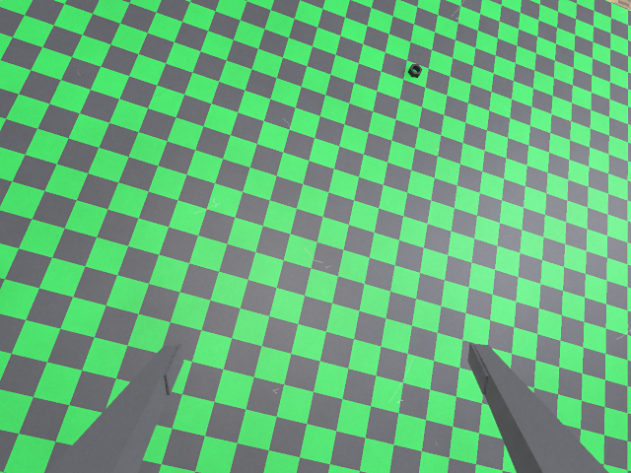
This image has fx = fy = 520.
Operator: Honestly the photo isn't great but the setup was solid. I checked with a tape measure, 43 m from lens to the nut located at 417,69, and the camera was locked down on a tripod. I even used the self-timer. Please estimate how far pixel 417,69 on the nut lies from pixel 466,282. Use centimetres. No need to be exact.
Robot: 18 centimeters.
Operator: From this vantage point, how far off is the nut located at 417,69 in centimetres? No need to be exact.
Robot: About 43 centimeters, going by the photo. Is 43 m a typo?
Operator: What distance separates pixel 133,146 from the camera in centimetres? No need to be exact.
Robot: 35 centimeters.
